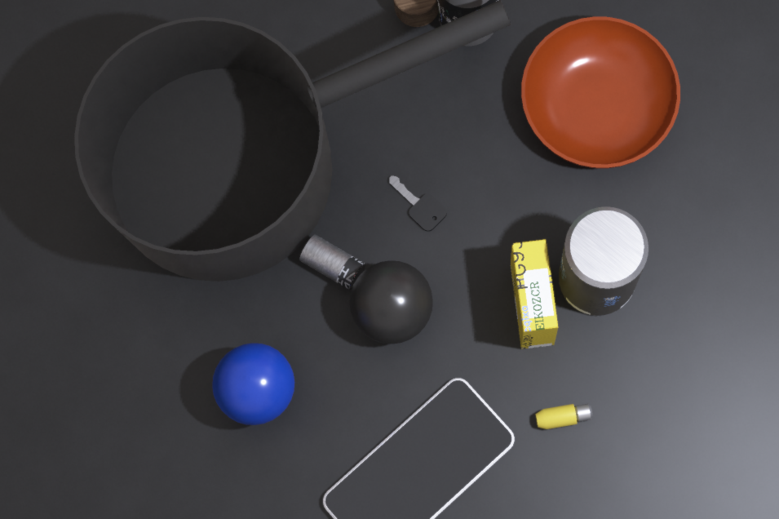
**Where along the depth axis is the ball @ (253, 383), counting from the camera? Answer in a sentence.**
In camera coordinates, the ball @ (253, 383) has a depth of 1.33 m.

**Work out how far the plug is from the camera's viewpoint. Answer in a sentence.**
Along the camera's viewing axis, the plug is 1.37 m out.

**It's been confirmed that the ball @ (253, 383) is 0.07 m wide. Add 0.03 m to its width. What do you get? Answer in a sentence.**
That comes to 0.1 m.

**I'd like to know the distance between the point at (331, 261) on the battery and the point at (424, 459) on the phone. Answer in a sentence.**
The point at (331, 261) on the battery and the point at (424, 459) on the phone are 0.2 m apart.

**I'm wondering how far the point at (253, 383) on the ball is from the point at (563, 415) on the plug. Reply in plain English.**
Straight-line distance, the point at (563, 415) on the plug to the point at (253, 383) on the ball: 0.28 m.

